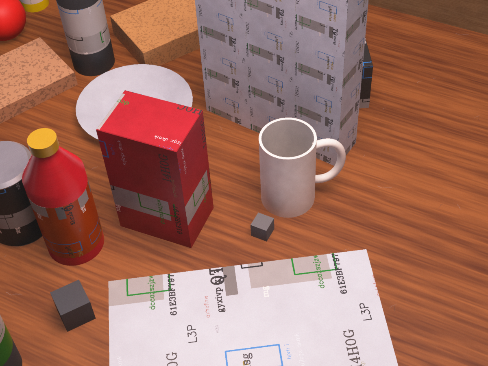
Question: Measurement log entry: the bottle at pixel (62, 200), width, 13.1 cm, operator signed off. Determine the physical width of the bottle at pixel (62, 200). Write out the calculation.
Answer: Actual size = 13.1 cm (from the question)
There's nothing to calculate: the width is 13.1 cm.
